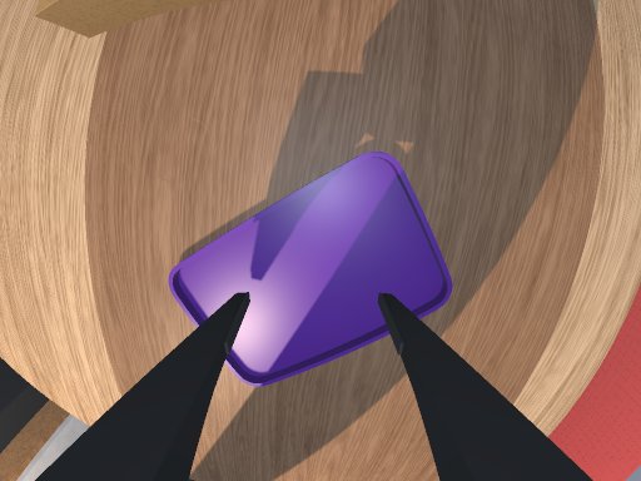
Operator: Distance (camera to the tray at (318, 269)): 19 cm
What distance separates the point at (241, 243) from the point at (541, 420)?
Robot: 43.1 cm.
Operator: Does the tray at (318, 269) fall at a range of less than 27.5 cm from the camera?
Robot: Yes.
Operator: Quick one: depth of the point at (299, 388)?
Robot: 22.3 cm.
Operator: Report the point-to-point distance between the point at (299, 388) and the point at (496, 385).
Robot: 19.6 cm.
